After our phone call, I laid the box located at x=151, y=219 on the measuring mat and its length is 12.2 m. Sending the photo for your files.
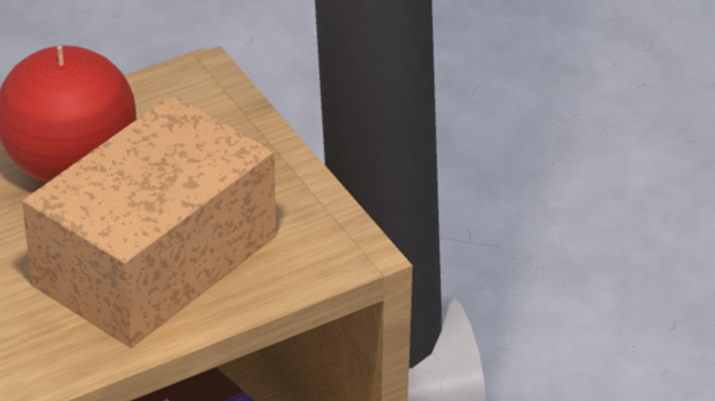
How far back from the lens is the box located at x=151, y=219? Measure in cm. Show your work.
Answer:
12.2 m can't be right, so I'll go by the picture.
True span ≈ 12.2 cm
Edges: (49, 295), (251, 139)
Span in the image = √((251 - 49)² + (295 - 139)²) = 255 px
Focal length ≈ 2570 px
Distance from the camera = focal length × true span / span in the image = 2570 × 12.2 / 255 = 123.0 cm
